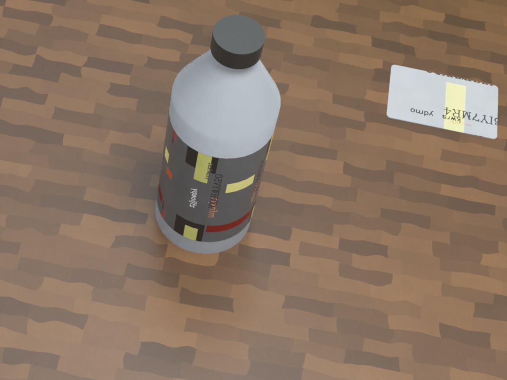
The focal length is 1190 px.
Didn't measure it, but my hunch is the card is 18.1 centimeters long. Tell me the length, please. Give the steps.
Distance from the camera ~ 91.6 cm
Edge pixels: (388, 90), (497, 112)
Apparent size = sqrt((497 - 388)**2 + (112 - 90)**2) = 111 px
Real size = distance from the camera * apparent size / focal length = 91.6 * 111 / 1190 = 8.5 cm
